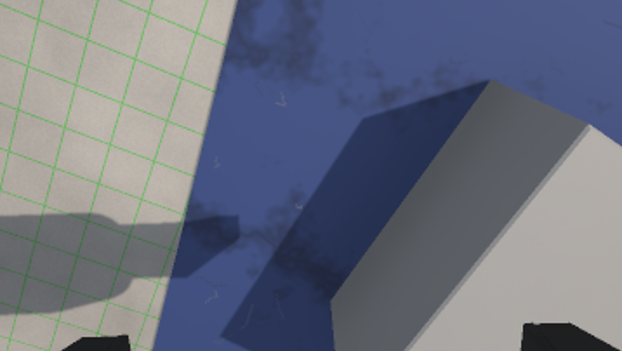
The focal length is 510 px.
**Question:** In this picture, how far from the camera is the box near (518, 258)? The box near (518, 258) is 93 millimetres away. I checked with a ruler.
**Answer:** 93 millimetres.

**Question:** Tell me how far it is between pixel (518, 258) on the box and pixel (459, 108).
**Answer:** 52 millimetres.

